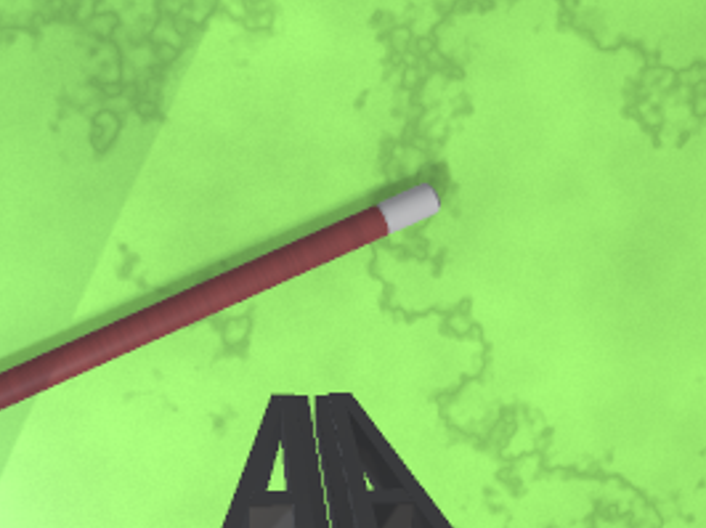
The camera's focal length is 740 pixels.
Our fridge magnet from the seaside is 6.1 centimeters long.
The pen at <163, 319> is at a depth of 17.4 centimeters.
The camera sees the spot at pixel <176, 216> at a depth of 17.8 centimeters.
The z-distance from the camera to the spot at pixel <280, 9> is 17.6 centimeters.
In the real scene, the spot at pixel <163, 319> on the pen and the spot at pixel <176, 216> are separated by 2.5 centimeters, point to point.
